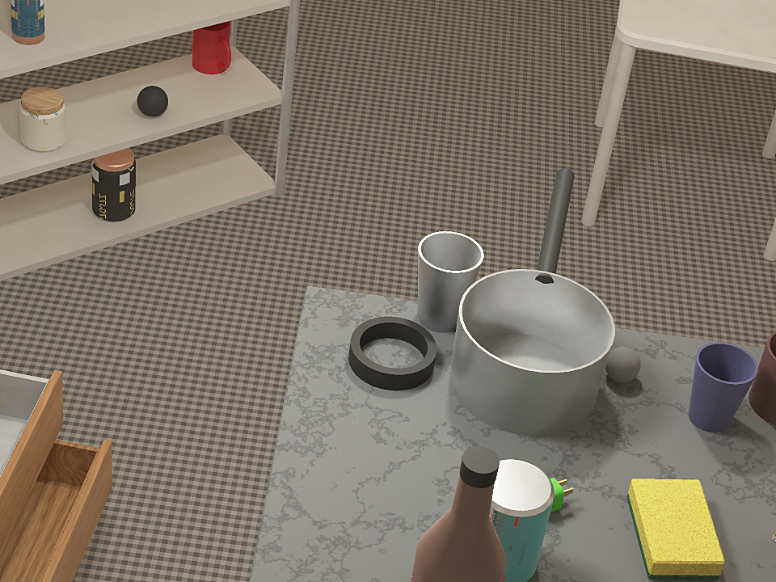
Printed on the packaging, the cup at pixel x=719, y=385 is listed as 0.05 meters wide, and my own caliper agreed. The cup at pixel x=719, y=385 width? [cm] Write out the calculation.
Physical size = 5.0 cm (from the question)
No estimate is needed, so the answer is 5.0 cm.
